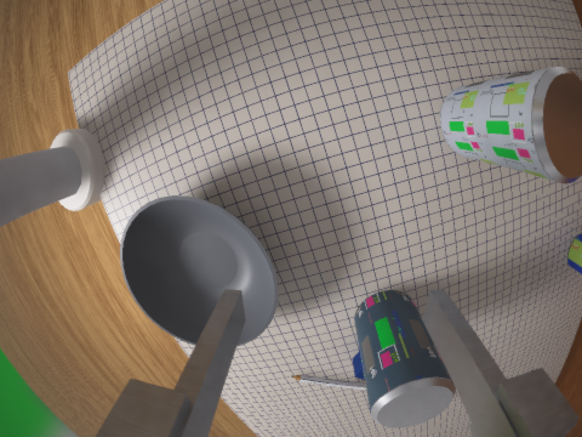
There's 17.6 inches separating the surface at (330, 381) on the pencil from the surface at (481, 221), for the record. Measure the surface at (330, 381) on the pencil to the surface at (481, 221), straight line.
17.6 inches
